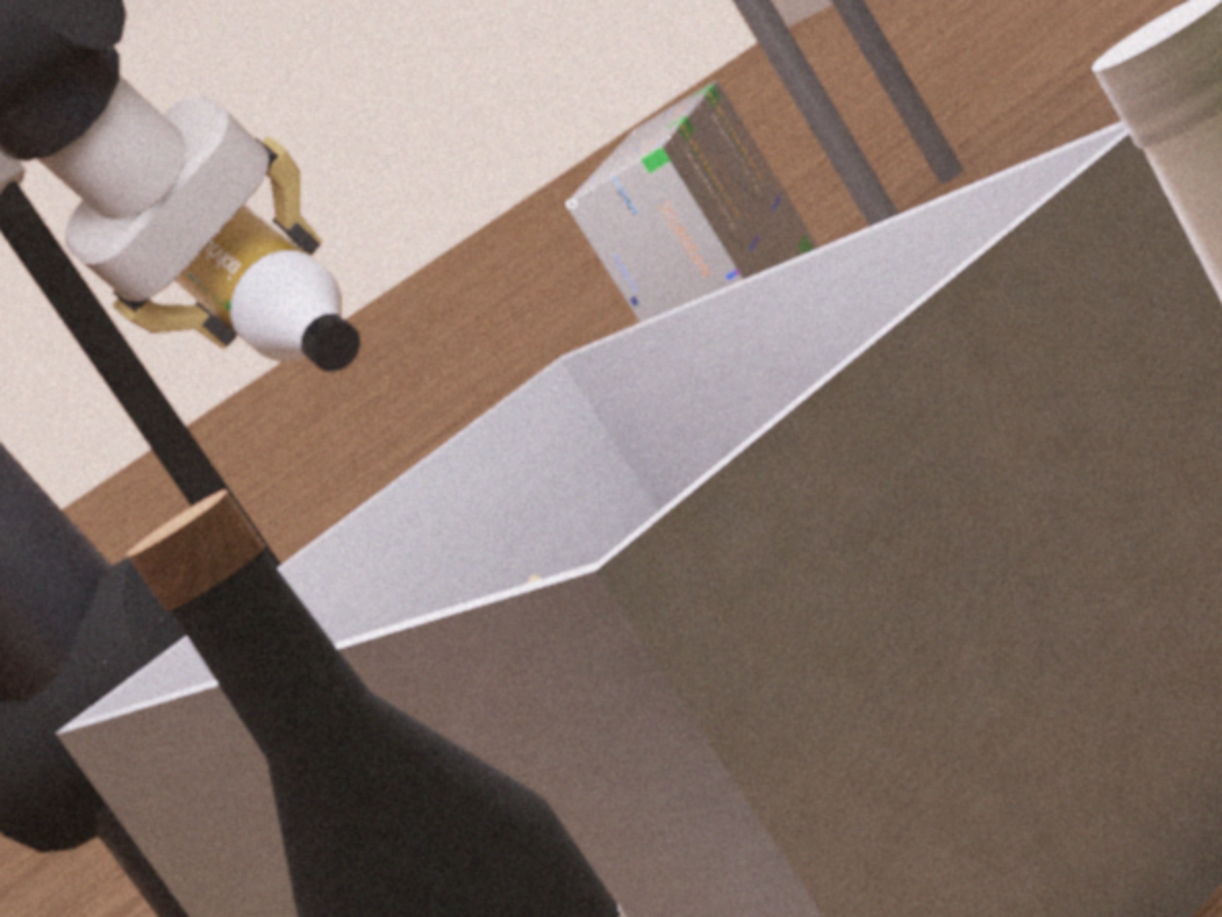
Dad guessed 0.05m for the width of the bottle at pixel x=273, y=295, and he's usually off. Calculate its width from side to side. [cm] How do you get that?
Depth ≈ 157.5 cm
Edge pixels: (245, 342), (314, 260)
Span in pixels = √((314 - 245)² + (342 - 260)²) = 107 px
Focal length ≈ 2850 px
Physical span = depth · span in pixels / focal length = 157.5 · 107 / 2850 = 5.9 cm
